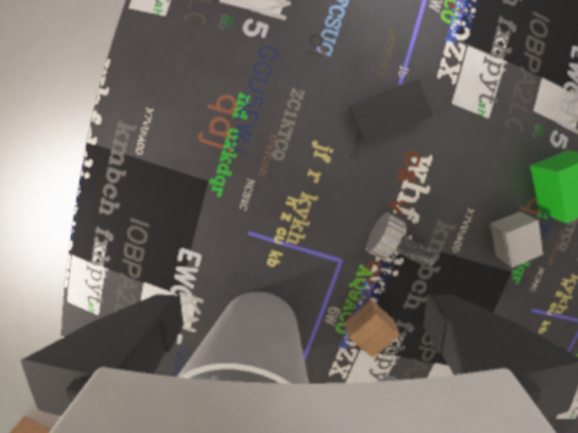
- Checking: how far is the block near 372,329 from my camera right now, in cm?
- around 26 centimeters
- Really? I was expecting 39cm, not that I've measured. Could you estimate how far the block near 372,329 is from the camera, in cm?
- around 26 centimeters
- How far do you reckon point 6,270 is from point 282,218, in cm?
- around 142.1 centimeters
